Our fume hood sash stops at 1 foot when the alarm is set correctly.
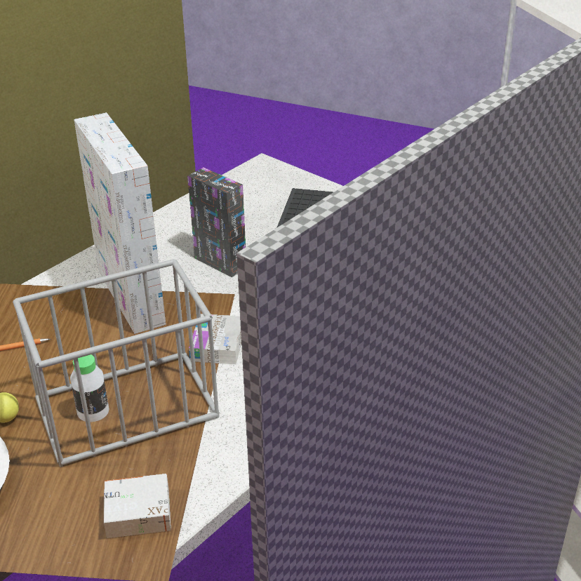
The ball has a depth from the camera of 4.3 feet.
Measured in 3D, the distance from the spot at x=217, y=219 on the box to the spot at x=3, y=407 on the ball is 1.6 feet.
